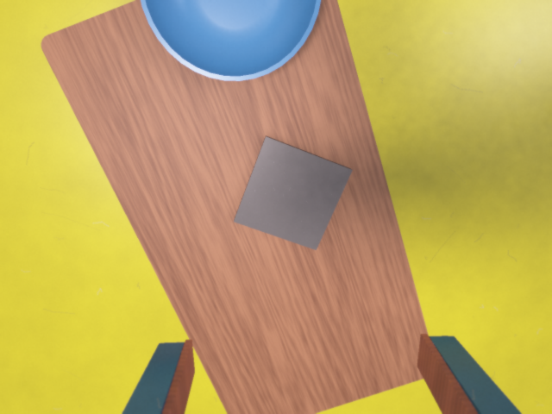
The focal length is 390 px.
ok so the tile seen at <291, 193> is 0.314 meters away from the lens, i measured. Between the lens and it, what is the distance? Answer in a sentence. The distance from the camera to the tile seen at <291, 193> is 0.314 meters.
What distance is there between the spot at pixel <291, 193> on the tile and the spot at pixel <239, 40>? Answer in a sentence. The Euclidean distance from the spot at pixel <291, 193> on the tile to the spot at pixel <239, 40> measures 0.122 meters.
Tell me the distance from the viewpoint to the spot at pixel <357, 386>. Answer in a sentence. The camera sees the spot at pixel <357, 386> at a depth of 0.385 meters.
